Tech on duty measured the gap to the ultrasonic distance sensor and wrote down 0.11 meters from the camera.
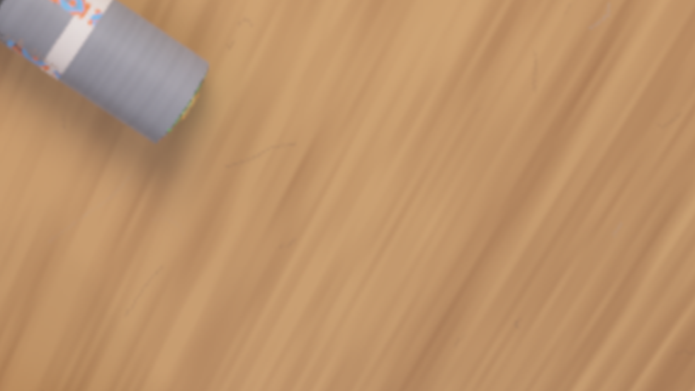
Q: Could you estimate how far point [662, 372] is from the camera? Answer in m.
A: 0.264 meters.
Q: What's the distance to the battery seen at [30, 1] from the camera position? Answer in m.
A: 0.21 meters.
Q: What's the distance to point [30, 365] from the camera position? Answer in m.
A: 0.258 meters.
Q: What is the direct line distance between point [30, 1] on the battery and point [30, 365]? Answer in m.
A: 0.086 meters.
